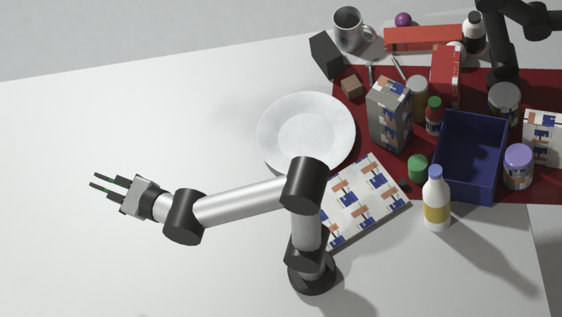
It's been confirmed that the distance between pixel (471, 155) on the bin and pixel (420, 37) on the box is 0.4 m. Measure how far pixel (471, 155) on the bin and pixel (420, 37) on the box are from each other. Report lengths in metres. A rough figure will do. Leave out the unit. 0.4
